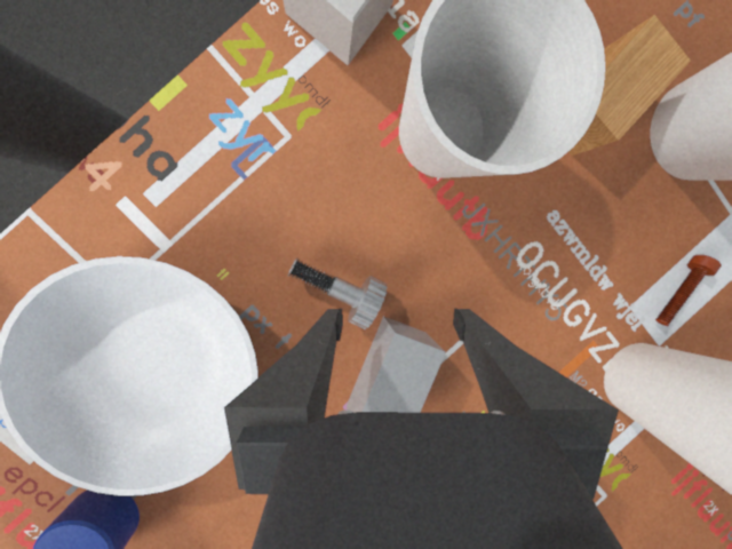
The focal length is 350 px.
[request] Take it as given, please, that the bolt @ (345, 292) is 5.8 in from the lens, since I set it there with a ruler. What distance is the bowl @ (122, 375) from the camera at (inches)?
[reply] 6 in
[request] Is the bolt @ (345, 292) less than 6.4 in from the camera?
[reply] Yes
